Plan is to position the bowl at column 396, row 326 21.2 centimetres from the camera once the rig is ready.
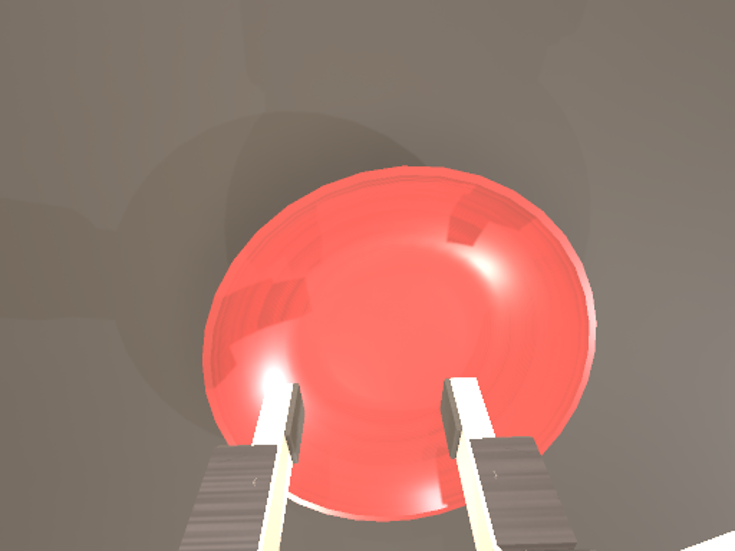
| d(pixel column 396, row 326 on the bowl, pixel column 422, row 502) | 8.7 centimetres |
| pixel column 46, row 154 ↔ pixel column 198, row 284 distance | 7.5 centimetres |
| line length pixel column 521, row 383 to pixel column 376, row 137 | 13.4 centimetres |
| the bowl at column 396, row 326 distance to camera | 17.2 centimetres |
